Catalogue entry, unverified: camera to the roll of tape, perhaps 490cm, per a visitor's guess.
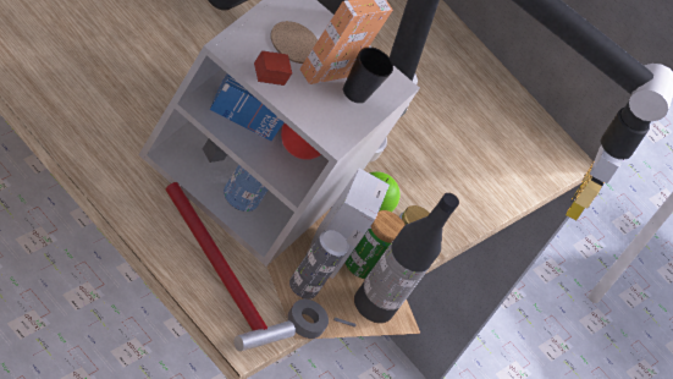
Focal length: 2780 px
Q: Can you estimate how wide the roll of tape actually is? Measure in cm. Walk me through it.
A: Depth ≈ 466.2 cm
Opposite edges: (294, 304), (321, 332)
Size in the image = √((321 - 294)² + (332 - 304)²) = 39 px
True size = depth × size in the image / focal length = 466.2 × 39 / 2780 = 6.5 cm
